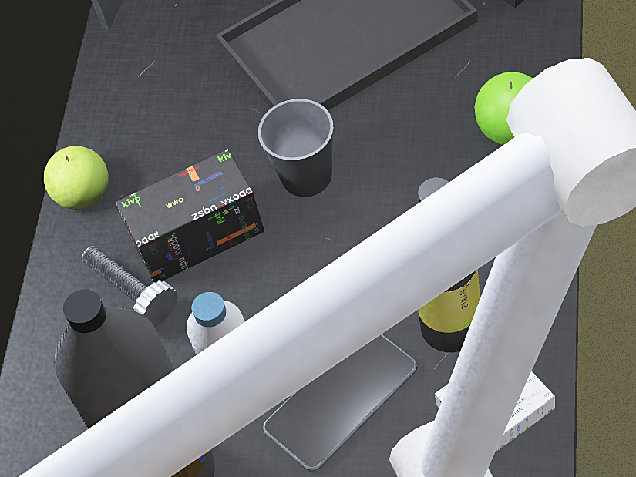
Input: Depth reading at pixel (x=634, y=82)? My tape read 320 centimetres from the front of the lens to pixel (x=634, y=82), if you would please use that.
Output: 320 centimetres.
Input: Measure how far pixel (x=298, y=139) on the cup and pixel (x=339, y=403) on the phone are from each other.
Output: ~36.7 centimetres.
